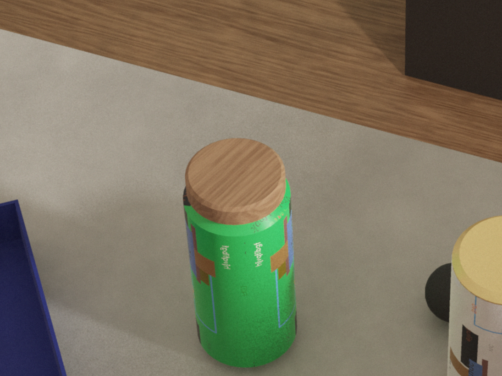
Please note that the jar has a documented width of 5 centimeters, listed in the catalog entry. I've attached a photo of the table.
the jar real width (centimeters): 5
